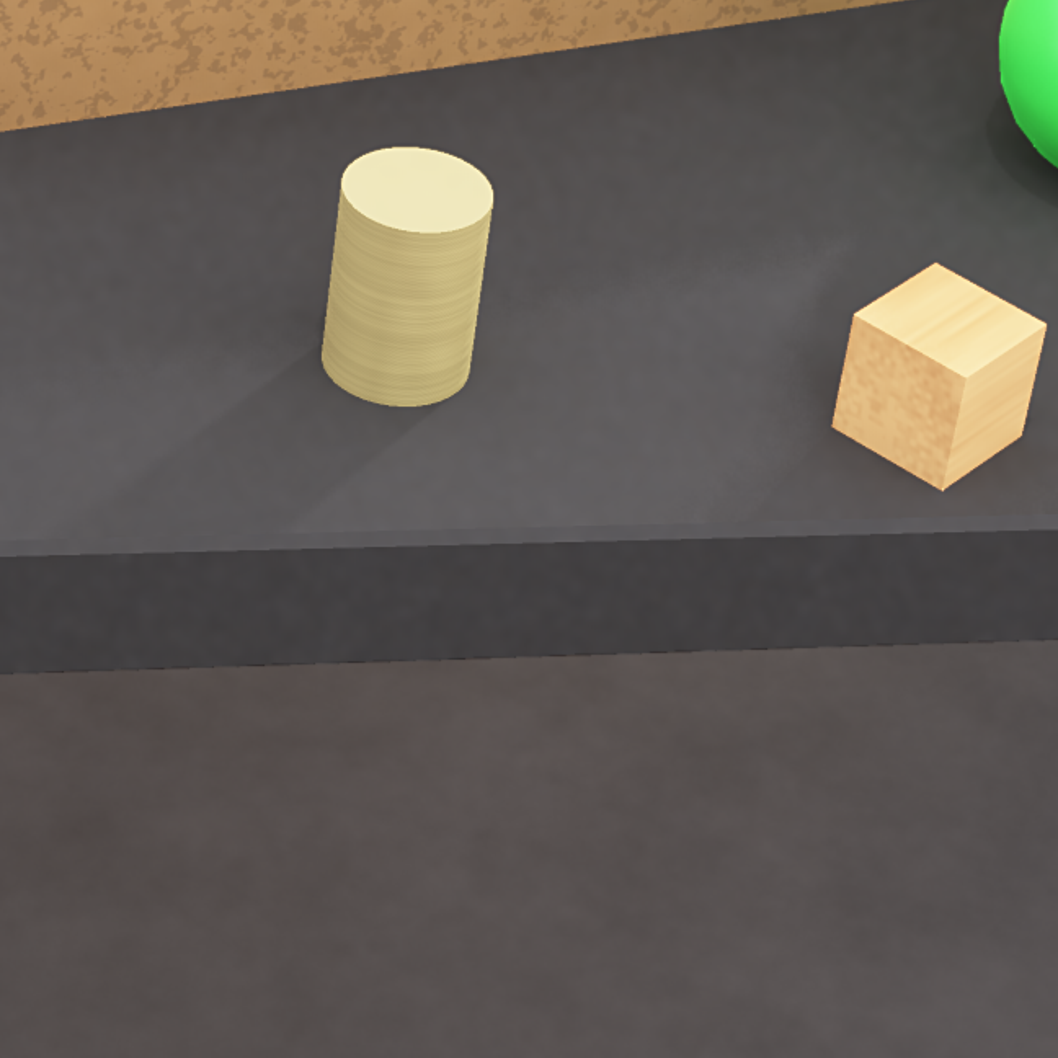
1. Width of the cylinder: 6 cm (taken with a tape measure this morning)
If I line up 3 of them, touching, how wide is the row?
18 cm.
